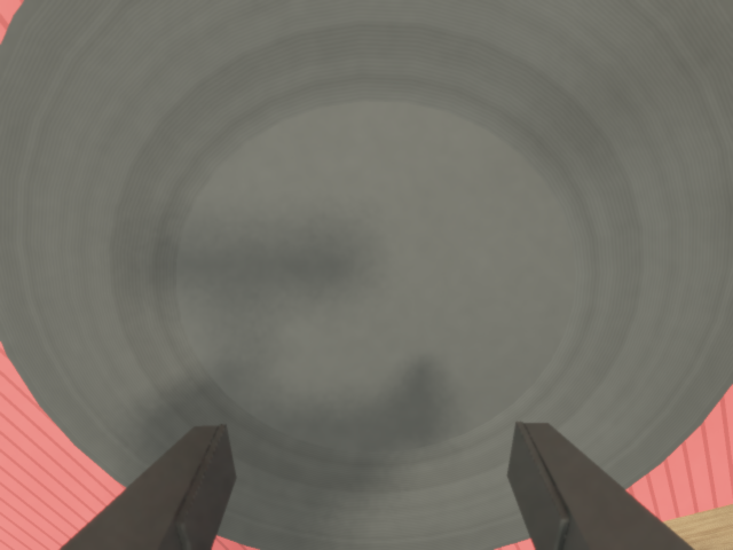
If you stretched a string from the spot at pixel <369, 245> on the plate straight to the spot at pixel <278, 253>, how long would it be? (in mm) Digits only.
33

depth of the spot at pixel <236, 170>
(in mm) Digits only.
135

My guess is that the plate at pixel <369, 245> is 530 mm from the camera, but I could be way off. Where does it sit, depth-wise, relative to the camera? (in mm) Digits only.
146

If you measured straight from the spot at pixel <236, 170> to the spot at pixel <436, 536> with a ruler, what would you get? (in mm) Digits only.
187

